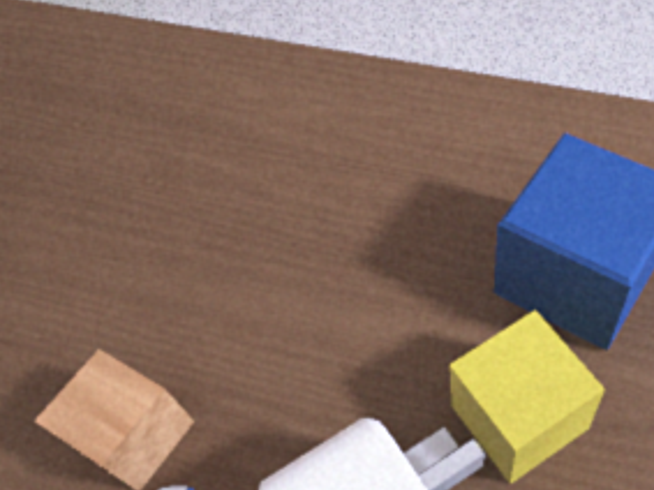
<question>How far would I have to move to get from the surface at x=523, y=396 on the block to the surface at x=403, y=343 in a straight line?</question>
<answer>Measured point to point, the surface at x=523, y=396 on the block and the surface at x=403, y=343 are 48 mm apart.</answer>
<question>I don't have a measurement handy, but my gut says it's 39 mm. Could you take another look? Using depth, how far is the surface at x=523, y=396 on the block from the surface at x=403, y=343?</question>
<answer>A string stretched from the surface at x=523, y=396 on the block to the surface at x=403, y=343 would measure 48 mm.</answer>
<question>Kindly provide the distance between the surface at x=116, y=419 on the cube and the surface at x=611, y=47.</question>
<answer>Measured in 3D, the distance from the surface at x=116, y=419 on the cube to the surface at x=611, y=47 is 1171 mm.</answer>
